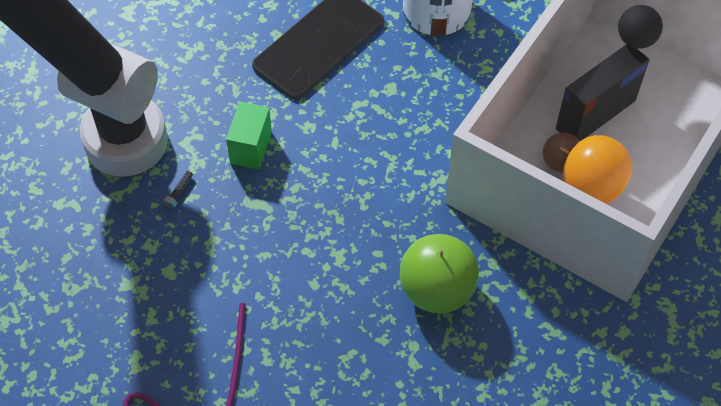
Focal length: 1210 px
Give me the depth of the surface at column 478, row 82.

Approx. 127.2 cm

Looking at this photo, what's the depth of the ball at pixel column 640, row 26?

Approx. 117 cm

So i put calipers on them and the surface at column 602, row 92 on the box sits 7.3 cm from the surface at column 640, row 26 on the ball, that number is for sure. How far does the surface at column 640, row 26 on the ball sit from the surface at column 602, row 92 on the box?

7.3 cm

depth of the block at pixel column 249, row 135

Approx. 117.9 cm

